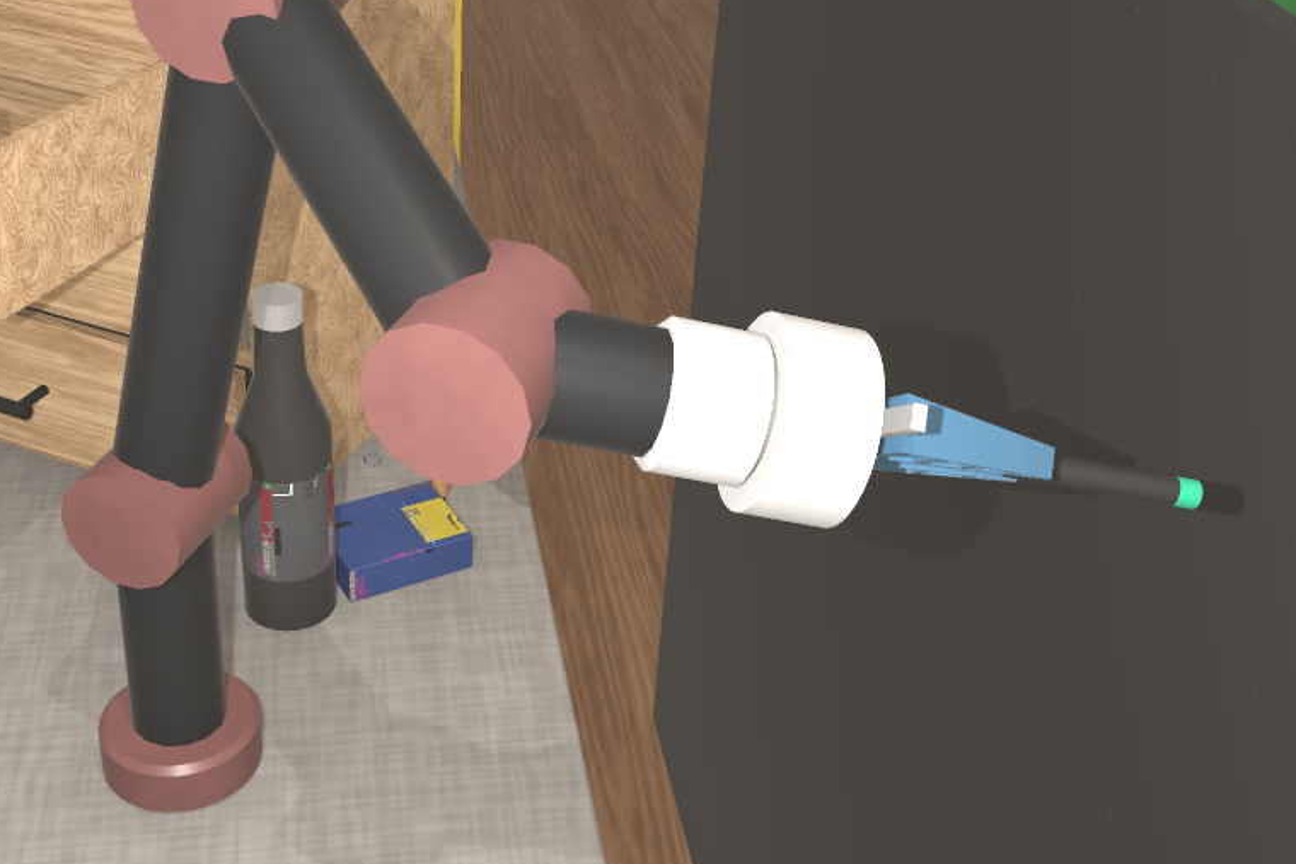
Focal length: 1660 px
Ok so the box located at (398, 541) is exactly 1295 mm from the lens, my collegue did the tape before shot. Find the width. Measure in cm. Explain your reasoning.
Distance = 129.5 cm (given)
Edges: (336, 556), (459, 520)
Span in the image = √((459 - 336)² + (556 - 520)²) = 128 px
True span = distance × span in the image / focal length = 129.5 × 128 / 1660 = 10.0 cm
